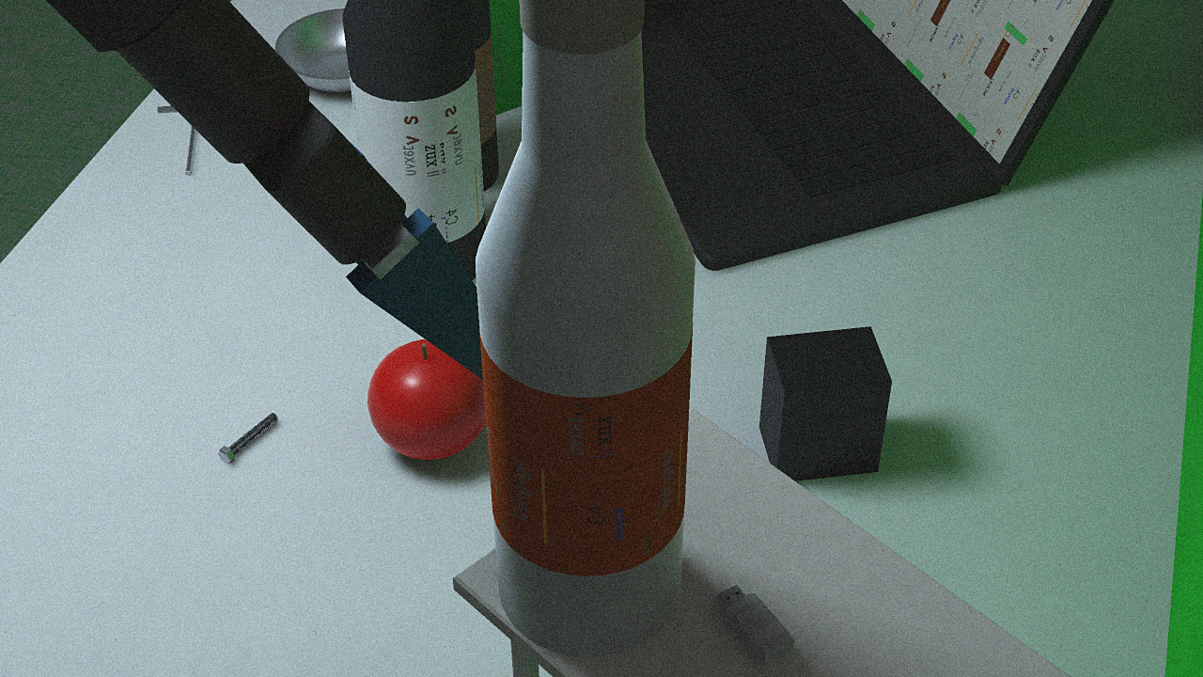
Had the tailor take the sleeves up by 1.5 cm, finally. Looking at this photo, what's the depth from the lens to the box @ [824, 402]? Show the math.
Real size ≈ 7.7 cm
Opposite edges: (760, 410), (888, 398)
Size in pixels = √((888 - 760)² + (410 - 398)²) = 129 px
Focal length ≈ 1690 px
Distance = focal length · real size / size in pixels = 1690 · 7.7 / 129 = 100.9 cm
